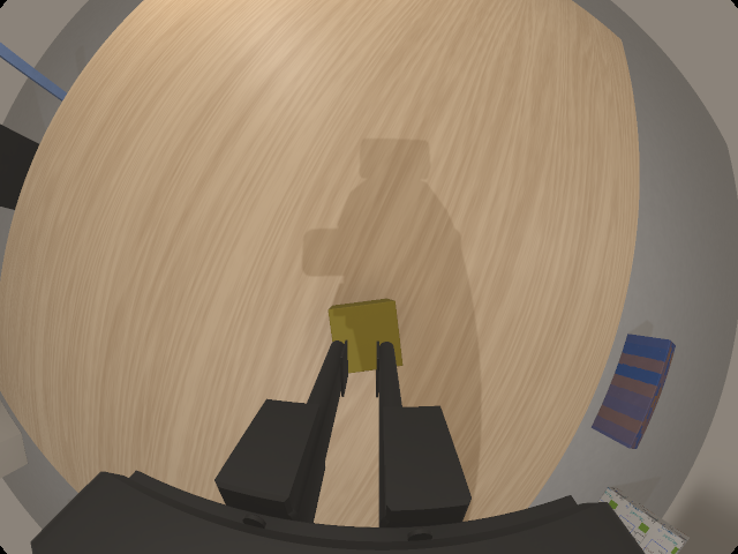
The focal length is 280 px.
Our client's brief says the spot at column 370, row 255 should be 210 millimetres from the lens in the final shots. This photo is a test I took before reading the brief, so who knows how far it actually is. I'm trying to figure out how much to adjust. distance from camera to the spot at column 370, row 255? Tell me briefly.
It's roughly 262 millimetres from the lens.
